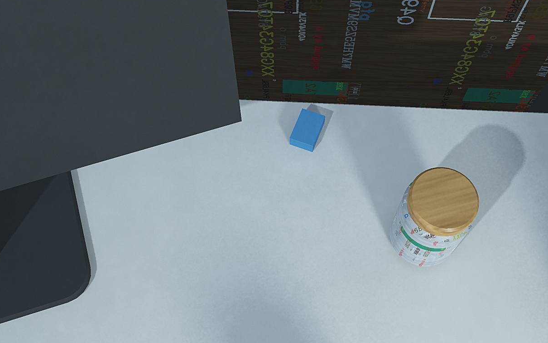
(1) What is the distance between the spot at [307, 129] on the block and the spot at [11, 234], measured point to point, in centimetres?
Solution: ~29.5 centimetres
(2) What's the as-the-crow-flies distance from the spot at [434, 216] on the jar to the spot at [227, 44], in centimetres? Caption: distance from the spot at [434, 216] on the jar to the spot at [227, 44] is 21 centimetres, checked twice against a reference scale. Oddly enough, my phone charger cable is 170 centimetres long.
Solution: 21 centimetres
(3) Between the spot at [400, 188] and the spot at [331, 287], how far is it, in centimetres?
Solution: ~12.1 centimetres
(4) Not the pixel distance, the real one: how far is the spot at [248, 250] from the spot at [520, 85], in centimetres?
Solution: ~77.6 centimetres
